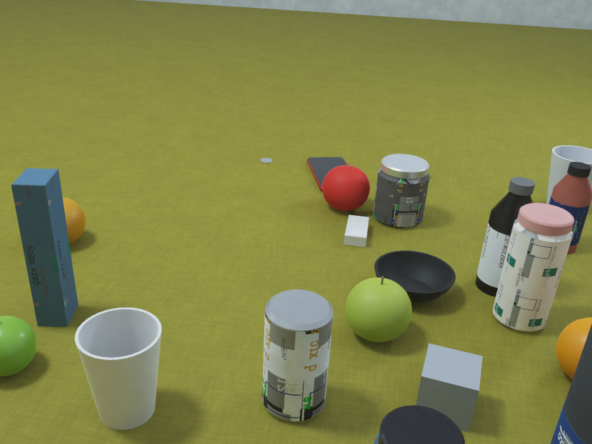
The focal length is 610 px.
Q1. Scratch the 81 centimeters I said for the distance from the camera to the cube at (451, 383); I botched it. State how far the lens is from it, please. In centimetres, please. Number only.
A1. 59.8

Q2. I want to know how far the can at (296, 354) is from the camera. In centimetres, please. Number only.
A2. 57.1

